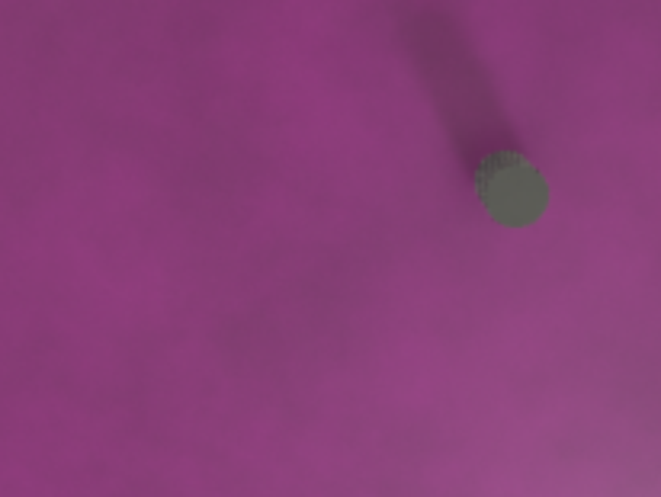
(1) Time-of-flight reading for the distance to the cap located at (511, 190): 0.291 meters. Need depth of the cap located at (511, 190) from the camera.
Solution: According to the information above, 0.291 meters.
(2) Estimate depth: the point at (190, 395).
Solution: 0.339 meters.
